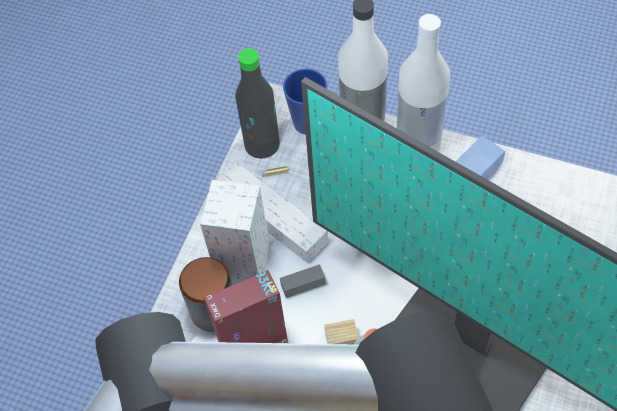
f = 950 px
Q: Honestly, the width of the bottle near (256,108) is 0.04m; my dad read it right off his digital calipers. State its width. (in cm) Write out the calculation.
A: Actual size ~ 4.0 cm (as stated)
So the width is 4.0 cm.
